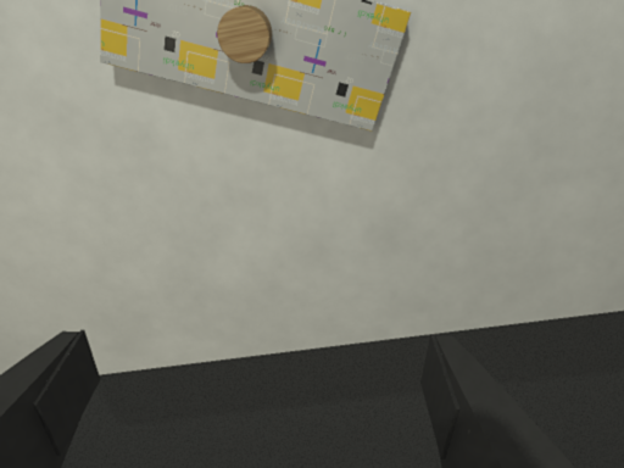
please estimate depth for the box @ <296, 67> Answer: Maybe 0.364 metres.
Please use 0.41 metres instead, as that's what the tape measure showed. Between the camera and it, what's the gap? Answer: Based on your figure, 0.41 metres.
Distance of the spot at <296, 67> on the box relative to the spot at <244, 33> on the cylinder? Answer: I get 0.063 metres.
